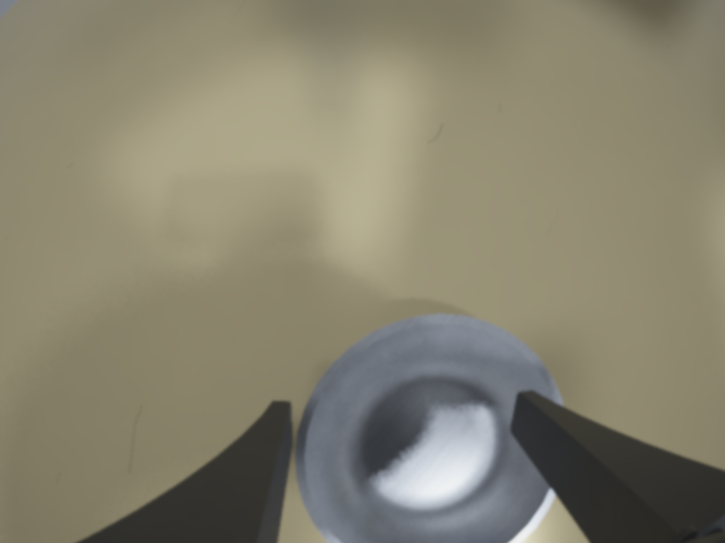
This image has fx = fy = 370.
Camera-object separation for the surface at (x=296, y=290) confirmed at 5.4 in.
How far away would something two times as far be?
That comes to 10.8 in.

